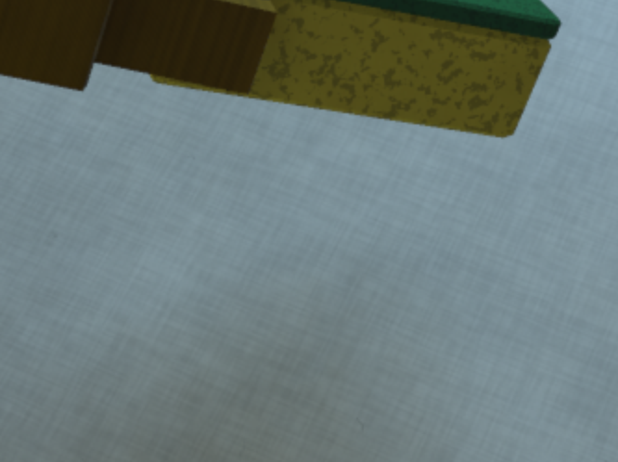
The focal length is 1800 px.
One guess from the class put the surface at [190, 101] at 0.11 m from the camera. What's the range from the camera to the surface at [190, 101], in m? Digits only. 0.608
